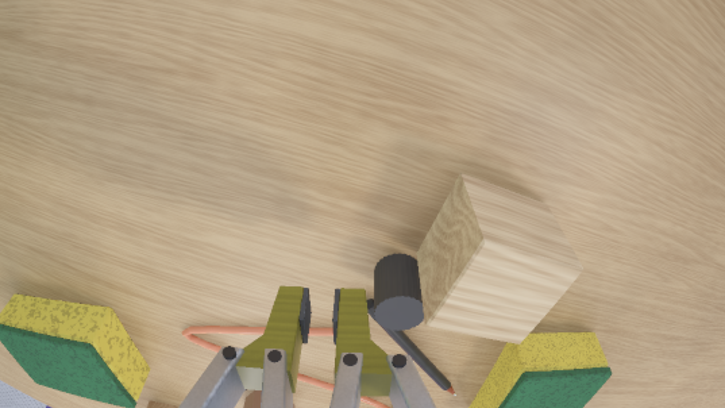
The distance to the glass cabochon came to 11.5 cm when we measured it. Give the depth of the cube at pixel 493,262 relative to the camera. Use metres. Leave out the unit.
0.132

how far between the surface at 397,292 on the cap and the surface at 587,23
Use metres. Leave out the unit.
0.132

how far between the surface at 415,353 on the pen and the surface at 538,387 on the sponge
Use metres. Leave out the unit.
0.073

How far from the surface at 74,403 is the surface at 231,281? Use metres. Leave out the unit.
0.313

